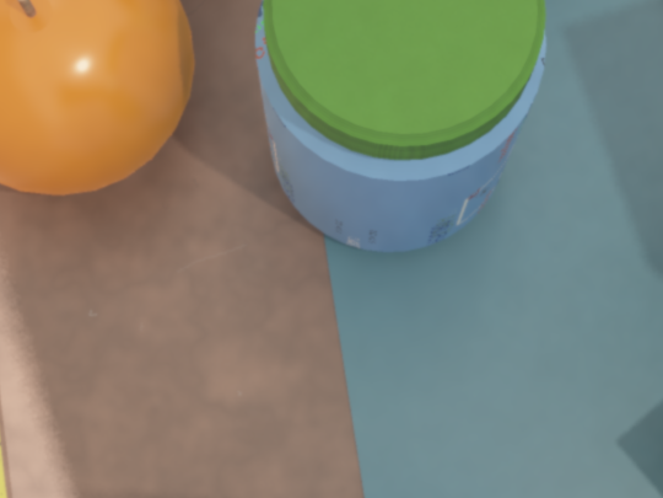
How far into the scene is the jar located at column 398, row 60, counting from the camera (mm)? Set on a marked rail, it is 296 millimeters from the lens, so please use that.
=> 296 millimeters
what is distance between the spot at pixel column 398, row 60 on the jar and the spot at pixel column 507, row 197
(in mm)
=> 107 millimeters
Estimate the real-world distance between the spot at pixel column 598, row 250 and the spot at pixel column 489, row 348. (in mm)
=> 41 millimeters
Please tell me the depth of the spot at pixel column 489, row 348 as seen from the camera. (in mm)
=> 385 millimeters
